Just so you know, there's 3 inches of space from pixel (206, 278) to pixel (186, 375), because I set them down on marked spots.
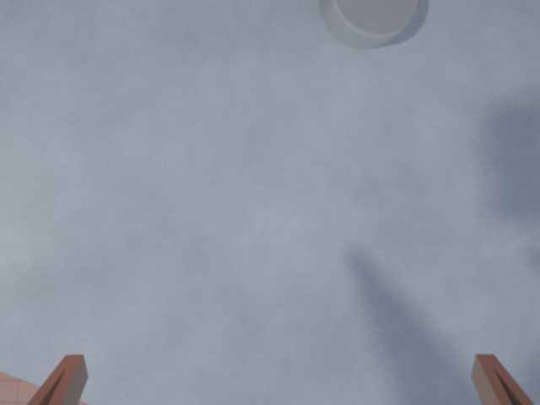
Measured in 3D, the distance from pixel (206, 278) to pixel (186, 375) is 3 inches.
